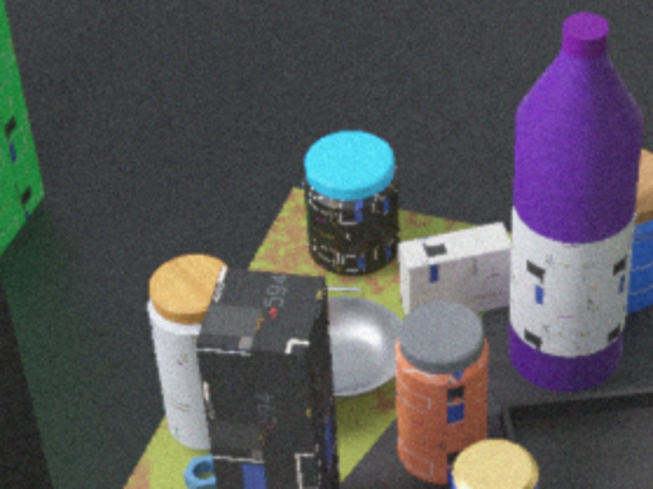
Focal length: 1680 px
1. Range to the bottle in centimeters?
Around 115.8 centimeters
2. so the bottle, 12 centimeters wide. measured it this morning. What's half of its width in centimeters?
6 centimeters
